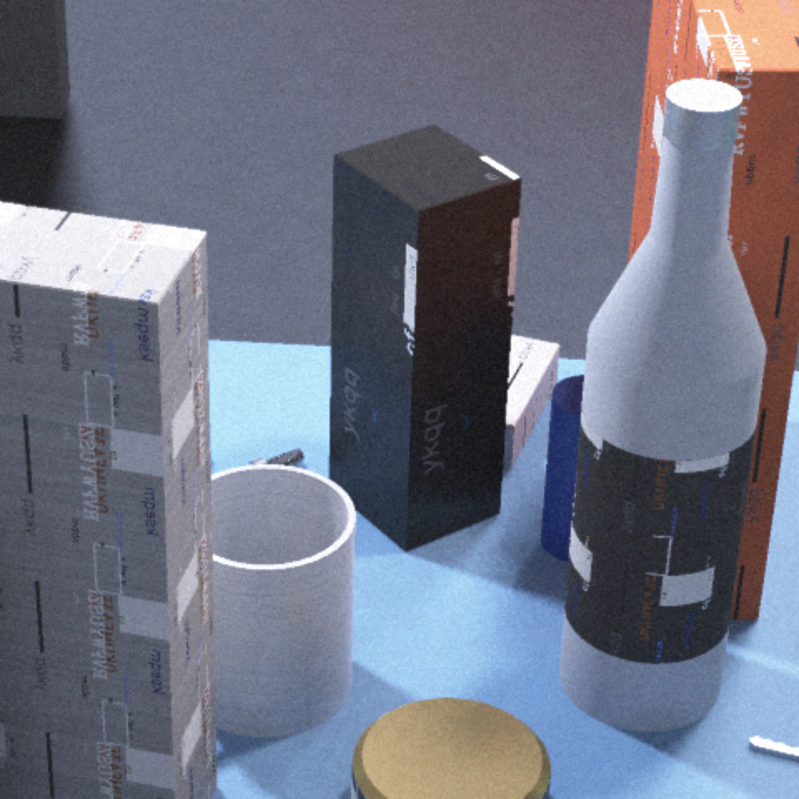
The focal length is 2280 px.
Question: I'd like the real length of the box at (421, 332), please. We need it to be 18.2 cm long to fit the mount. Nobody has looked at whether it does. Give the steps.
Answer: Depth ≈ 113.3 cm
Edge pixels: (420, 545), (427, 127)
Size in pixels = √((427 - 420)² + (545 - 127)²) = 418 px
Actual size = depth × size in pixels / focal length = 113.3 × 418 / 2280 = 20.8 cm
